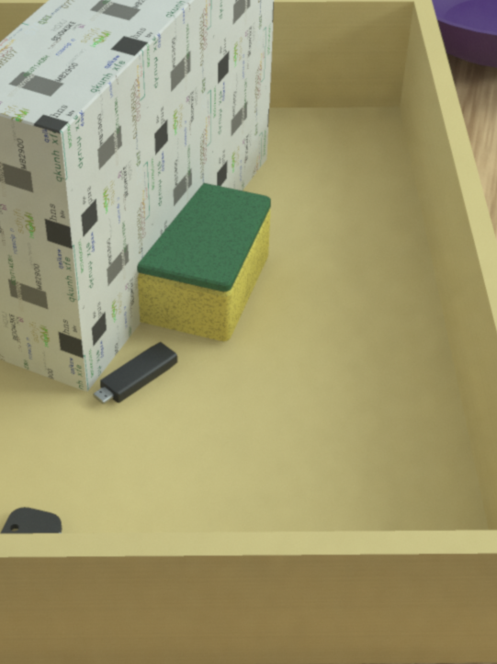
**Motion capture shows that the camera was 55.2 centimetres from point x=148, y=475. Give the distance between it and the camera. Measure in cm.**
55.2 centimetres.

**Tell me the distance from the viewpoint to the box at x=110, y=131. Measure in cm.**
52.3 centimetres.

